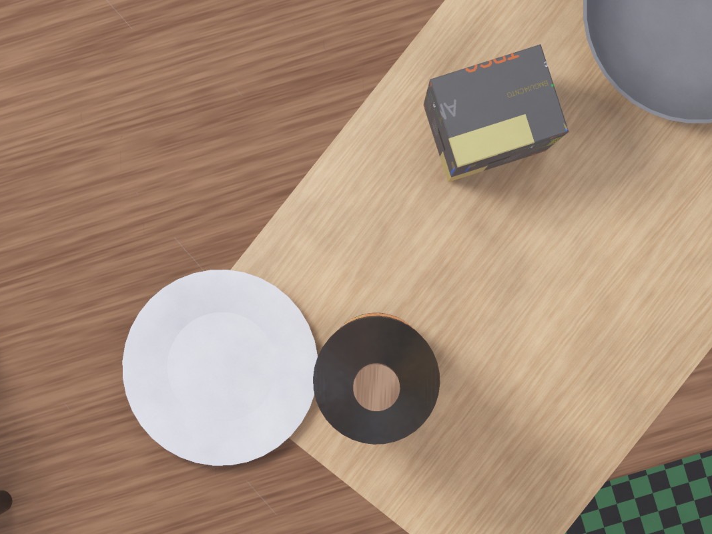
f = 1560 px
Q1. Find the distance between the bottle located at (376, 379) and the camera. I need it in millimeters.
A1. 997

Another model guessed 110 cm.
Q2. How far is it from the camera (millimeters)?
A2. 997

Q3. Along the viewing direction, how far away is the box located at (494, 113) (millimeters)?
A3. 1149

